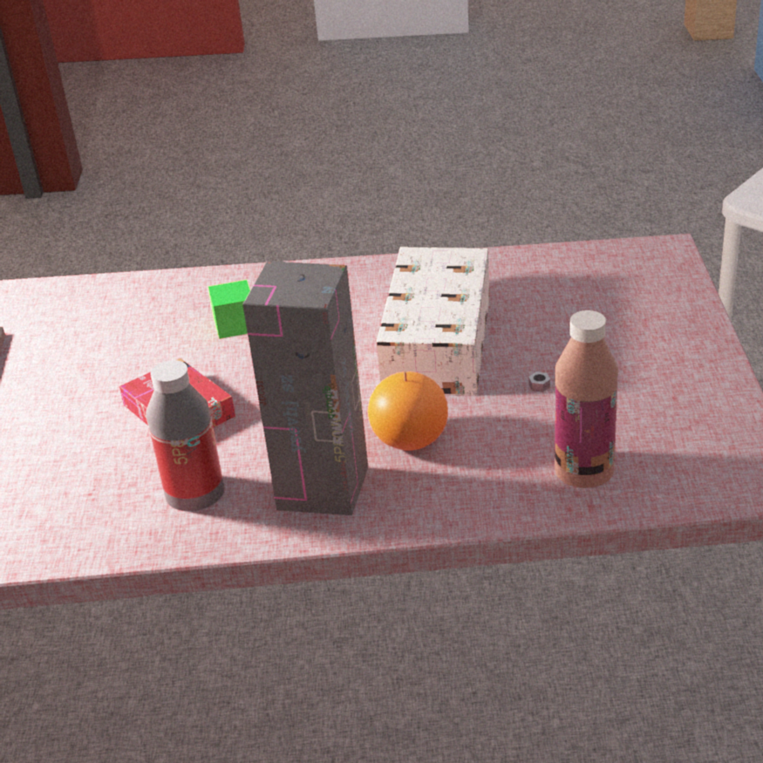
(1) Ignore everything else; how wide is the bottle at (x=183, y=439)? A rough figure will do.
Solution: roughly 0.05 m
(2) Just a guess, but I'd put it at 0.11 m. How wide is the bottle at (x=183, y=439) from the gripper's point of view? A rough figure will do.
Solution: roughly 0.05 m
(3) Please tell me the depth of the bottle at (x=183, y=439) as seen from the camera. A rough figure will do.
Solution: roughly 1.09 m
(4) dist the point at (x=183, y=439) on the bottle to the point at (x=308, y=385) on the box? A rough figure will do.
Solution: roughly 0.13 m
